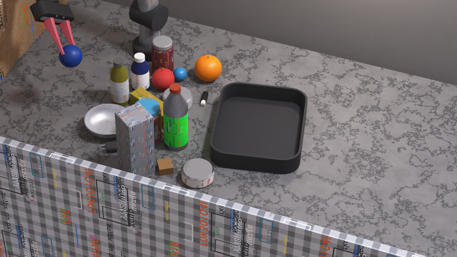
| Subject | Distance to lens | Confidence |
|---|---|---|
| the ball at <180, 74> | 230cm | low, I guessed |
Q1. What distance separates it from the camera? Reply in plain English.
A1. I'd say 304cm.

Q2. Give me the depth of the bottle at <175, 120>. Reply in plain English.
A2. Approximately 276cm.

